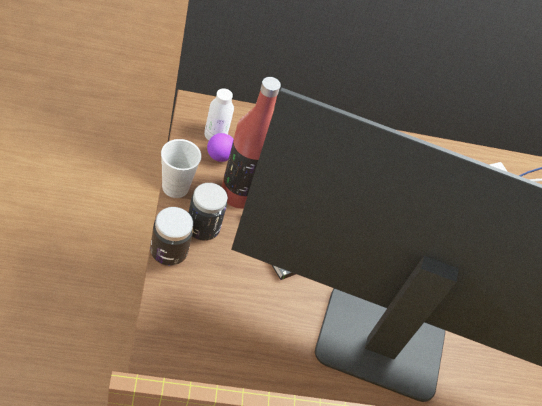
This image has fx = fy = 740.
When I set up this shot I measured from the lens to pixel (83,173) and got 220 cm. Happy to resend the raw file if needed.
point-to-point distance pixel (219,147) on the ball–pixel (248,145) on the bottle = 17 cm
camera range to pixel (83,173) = 220 cm
